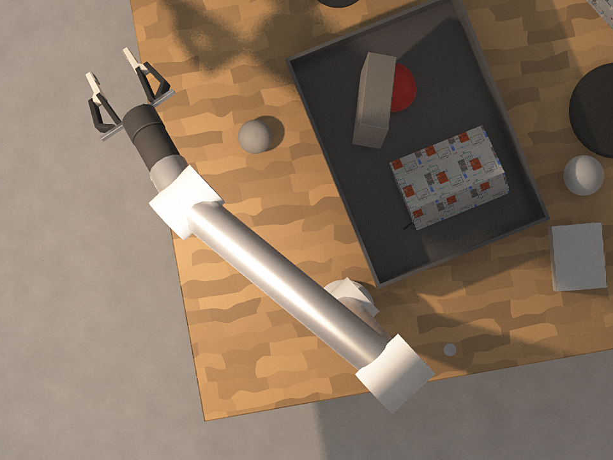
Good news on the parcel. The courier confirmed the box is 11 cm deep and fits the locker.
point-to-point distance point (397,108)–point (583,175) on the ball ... 32 cm.
